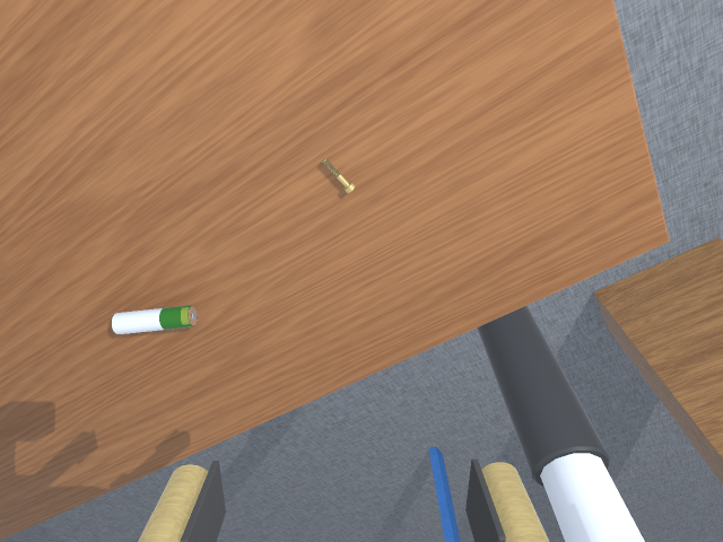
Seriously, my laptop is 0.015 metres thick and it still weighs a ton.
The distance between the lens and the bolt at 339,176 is 0.3 metres.
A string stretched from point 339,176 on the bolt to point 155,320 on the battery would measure 0.2 metres.
